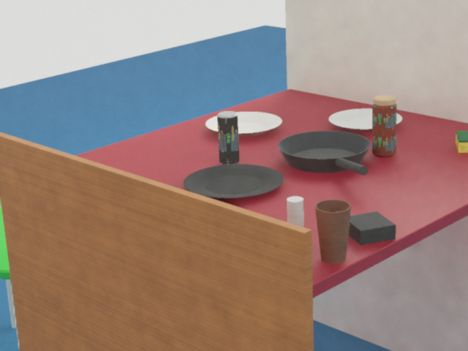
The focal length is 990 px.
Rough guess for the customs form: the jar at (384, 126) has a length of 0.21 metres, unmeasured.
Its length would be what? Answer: 0.16 metres
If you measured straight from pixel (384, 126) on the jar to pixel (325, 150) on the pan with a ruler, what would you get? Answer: 0.18 metres
